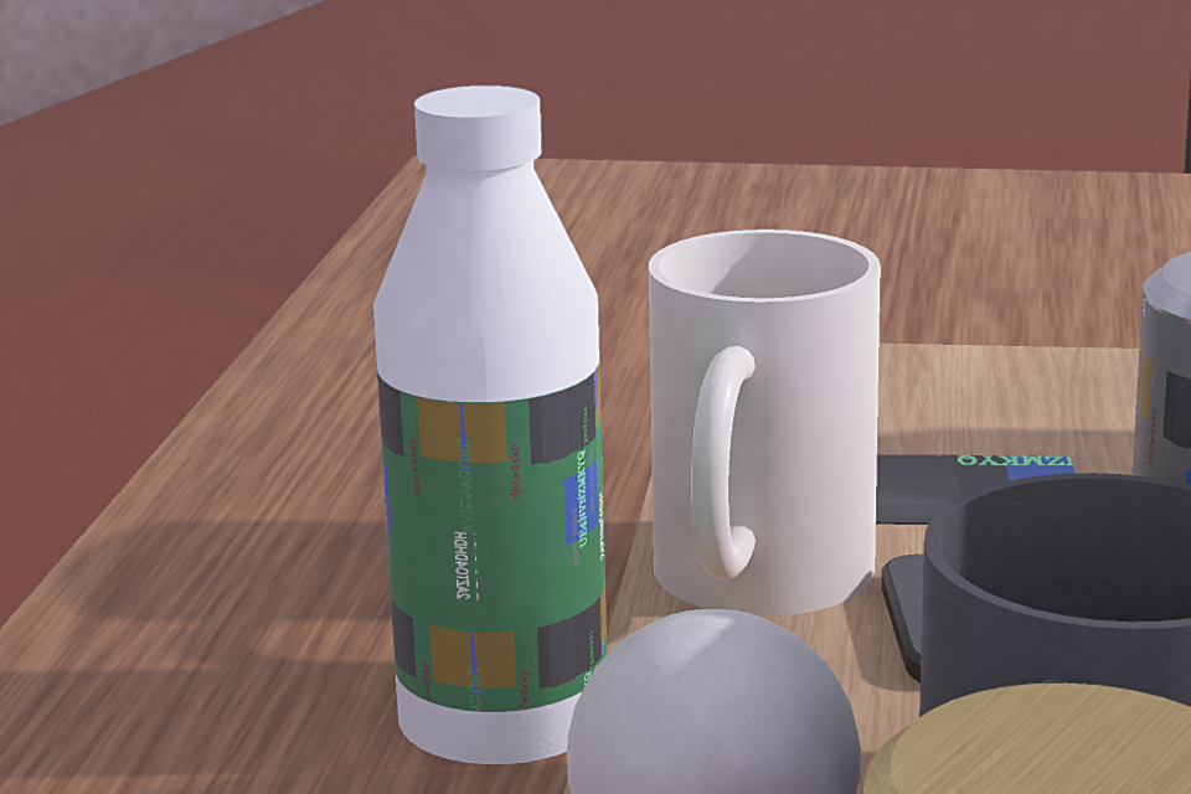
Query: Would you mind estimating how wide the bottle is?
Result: 0.054 m
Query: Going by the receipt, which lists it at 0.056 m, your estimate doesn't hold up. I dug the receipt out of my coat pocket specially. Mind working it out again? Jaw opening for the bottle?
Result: 0.056 m
